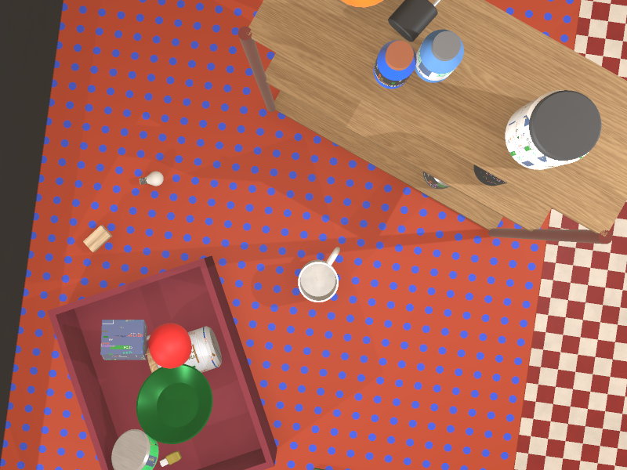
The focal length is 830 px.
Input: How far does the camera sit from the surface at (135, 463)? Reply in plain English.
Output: About 58.2in from the camera.
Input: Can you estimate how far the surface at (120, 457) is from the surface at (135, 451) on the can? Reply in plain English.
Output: 1.3in
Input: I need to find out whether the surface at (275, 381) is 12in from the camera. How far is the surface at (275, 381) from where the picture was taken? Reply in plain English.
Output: Looks like 64.1in.
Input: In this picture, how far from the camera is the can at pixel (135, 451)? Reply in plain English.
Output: 58.6in, roughly.
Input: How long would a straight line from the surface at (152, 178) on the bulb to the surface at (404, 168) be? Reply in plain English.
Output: They're about 19.1in apart.
